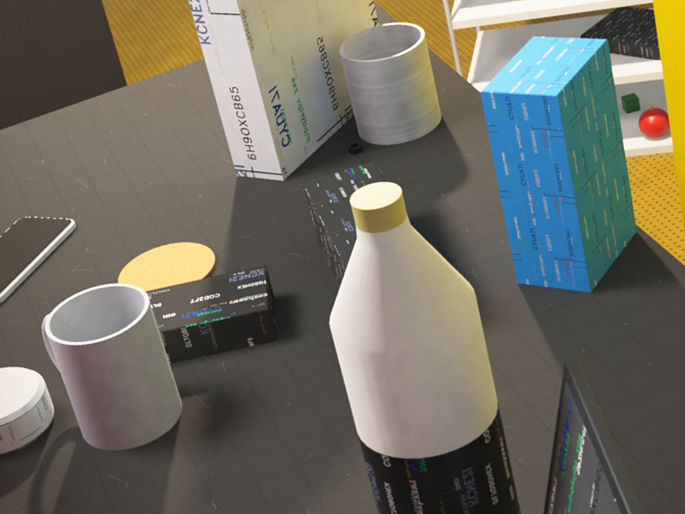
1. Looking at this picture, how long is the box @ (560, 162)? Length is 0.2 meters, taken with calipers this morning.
0.2 meters
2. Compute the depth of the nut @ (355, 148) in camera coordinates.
roughly 1.7 meters
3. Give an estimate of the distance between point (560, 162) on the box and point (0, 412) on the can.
roughly 0.5 meters
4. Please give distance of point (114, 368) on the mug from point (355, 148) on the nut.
roughly 0.5 meters
